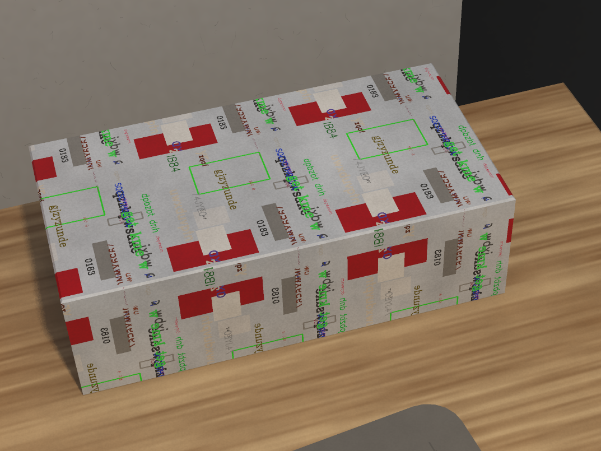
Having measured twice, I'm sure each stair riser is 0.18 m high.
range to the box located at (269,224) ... 0.494 m.
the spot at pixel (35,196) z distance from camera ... 0.79 m.
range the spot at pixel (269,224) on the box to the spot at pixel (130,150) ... 0.076 m.
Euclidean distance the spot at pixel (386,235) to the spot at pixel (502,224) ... 0.05 m.
